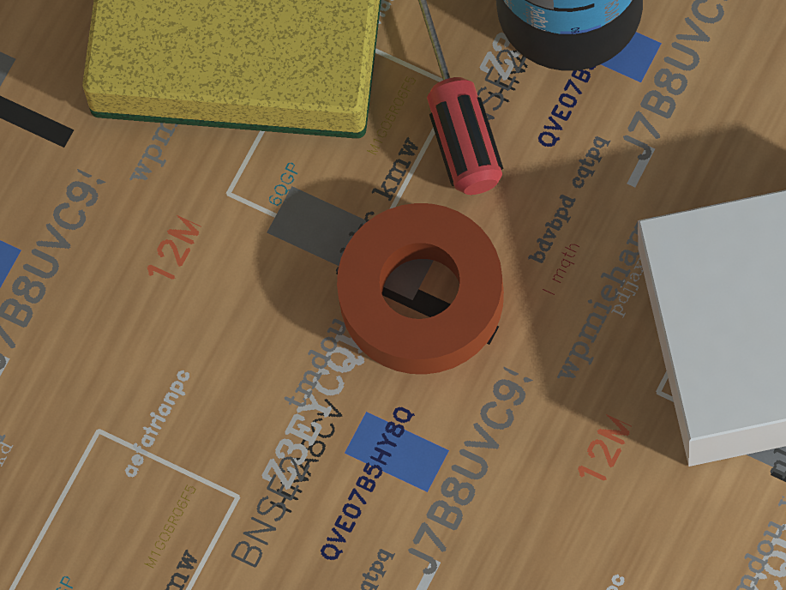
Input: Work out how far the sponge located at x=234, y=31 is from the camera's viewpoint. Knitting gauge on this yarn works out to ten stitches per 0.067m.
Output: The sponge located at x=234, y=31 sits about 1.96m away.
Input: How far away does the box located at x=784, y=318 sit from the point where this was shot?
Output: I'd say 1.91m.
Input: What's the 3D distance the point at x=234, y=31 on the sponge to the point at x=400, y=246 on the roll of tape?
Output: ~0.11m
